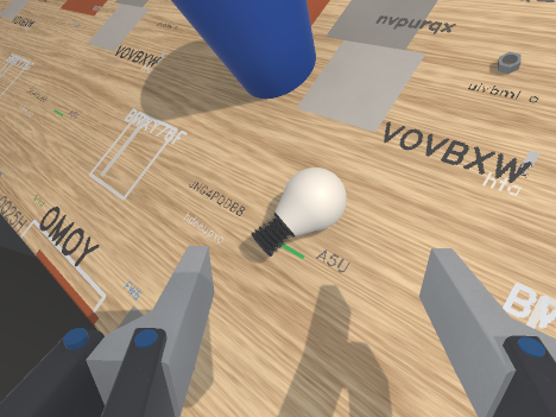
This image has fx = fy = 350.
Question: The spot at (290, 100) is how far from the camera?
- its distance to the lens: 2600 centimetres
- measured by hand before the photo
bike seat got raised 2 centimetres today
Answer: 2600 centimetres can't be right. It looks like about 23.9 centimetres.

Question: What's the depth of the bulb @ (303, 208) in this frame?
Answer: around 16.6 centimetres

